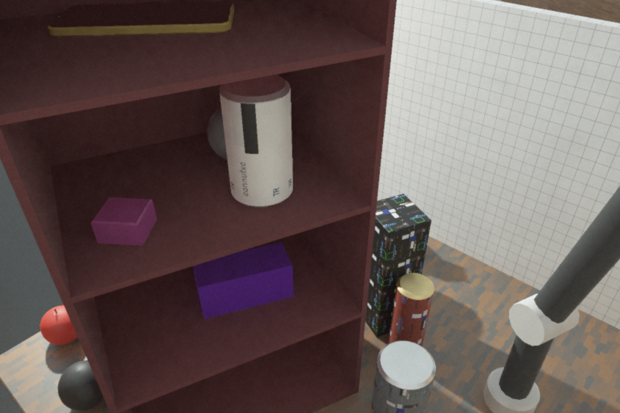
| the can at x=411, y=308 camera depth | 27.7 inches. |
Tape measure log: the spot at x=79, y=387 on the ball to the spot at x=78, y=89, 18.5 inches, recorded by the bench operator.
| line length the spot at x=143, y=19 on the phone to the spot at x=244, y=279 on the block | 11.8 inches. |
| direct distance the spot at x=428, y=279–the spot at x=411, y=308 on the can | 1.9 inches. |
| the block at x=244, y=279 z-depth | 23.3 inches. |
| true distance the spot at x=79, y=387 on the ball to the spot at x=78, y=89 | 18.5 inches. |
